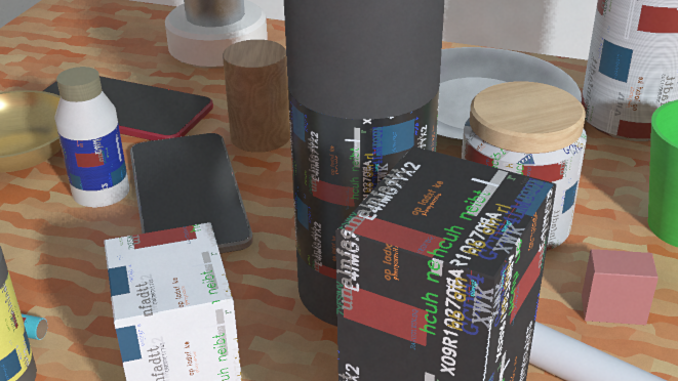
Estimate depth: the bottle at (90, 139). 68 cm
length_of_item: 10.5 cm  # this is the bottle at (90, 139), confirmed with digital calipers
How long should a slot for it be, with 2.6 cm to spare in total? 13.1 cm
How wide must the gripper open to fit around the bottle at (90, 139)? 4.3 cm
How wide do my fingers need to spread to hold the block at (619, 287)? 4.3 cm
